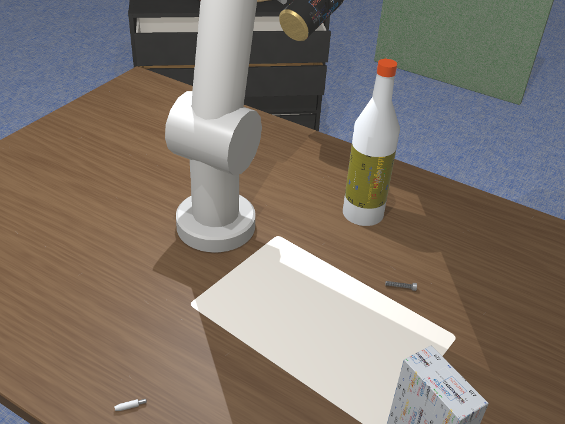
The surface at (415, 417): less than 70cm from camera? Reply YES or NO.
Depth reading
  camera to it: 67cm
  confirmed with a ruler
YES.
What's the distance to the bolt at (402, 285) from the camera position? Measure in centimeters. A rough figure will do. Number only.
96
